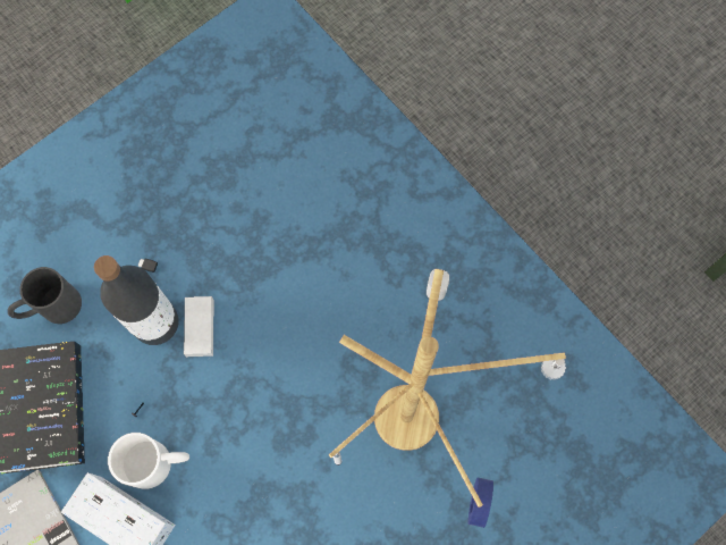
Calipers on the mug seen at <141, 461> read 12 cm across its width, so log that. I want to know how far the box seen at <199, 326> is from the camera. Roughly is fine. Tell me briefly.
Depth: 198 cm.

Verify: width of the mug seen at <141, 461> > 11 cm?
Yep.

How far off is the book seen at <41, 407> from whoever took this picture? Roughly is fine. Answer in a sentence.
It's 191 cm away.

